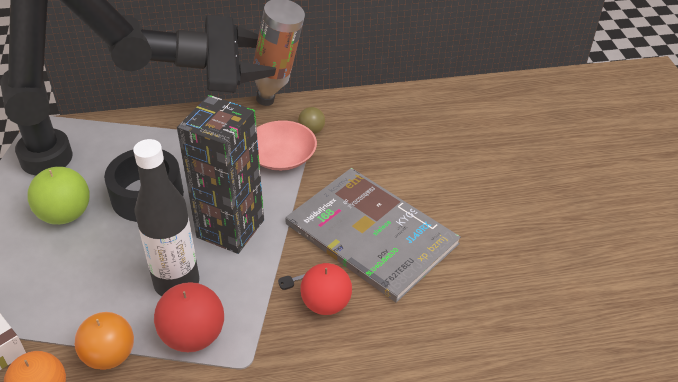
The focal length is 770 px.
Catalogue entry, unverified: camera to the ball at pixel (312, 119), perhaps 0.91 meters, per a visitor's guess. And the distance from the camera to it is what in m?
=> 1.19 meters
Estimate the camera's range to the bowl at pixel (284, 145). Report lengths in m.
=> 1.19 meters
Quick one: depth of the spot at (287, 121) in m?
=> 1.2 meters
